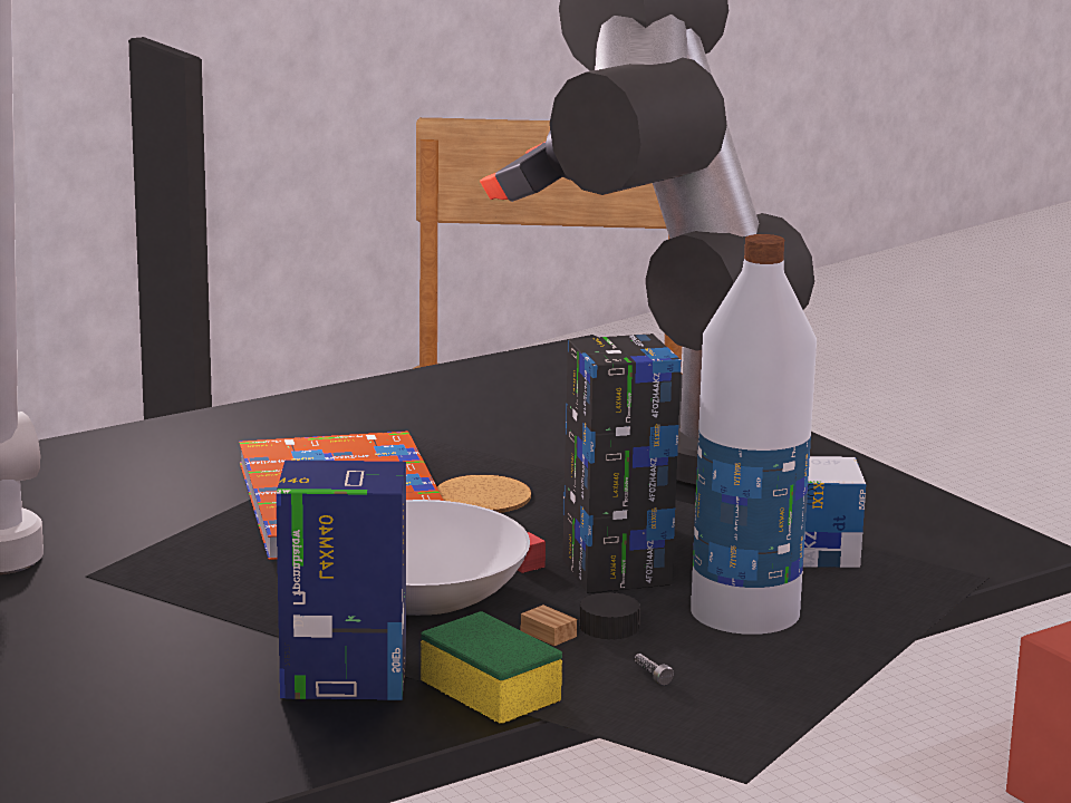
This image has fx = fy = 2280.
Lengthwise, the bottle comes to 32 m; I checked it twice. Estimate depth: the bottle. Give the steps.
32 m can't be right, so I'll go by the picture.
True size ≈ 31.6 cm
Edge pixels: (742, 632), (766, 235)
Apparent size = √((766 − 742)² + (632 − 235)²) = 398 px
Distance from the camera = focal length × true size / apparent size = 2280 × 31.6 / 398 = 181.0 cm
